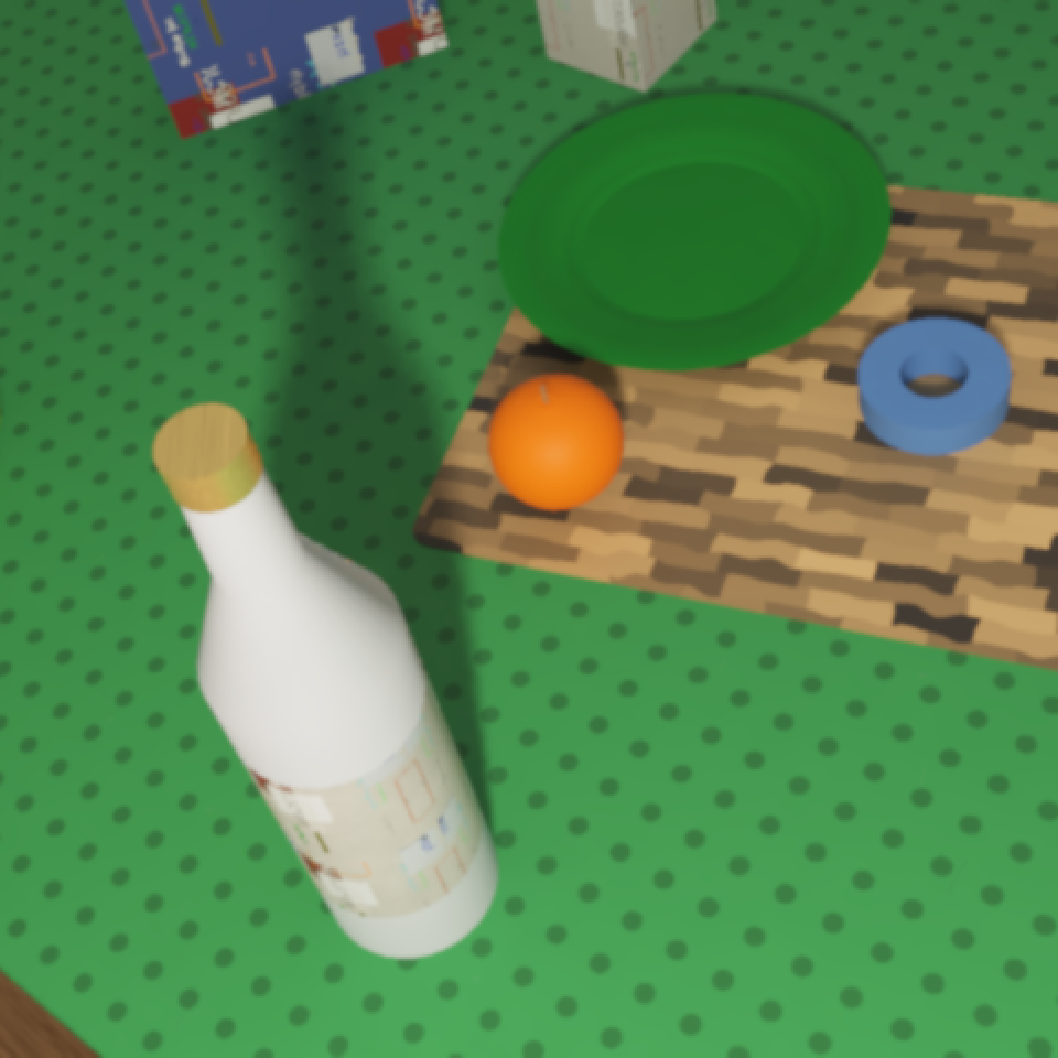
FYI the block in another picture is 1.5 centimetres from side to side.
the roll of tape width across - 7 centimetres.
